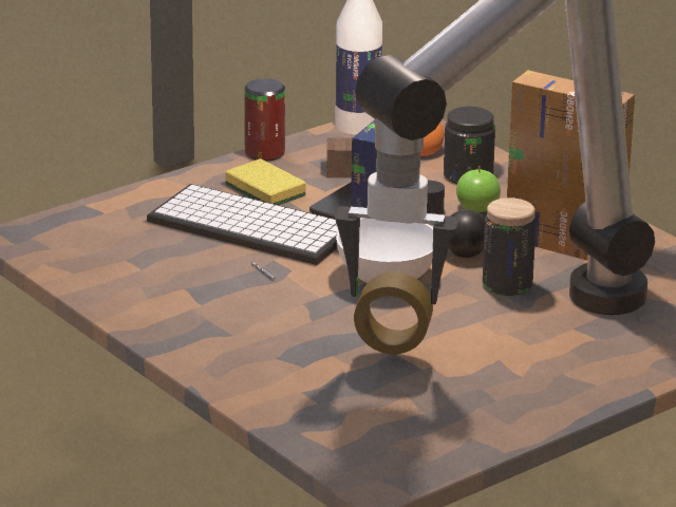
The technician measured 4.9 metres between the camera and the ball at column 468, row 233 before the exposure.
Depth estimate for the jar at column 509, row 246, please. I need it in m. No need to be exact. Around 4.8 metres
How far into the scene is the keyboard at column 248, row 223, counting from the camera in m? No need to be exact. Around 5 metres
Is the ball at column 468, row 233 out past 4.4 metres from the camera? Yes
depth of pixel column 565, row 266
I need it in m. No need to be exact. Around 4.9 metres
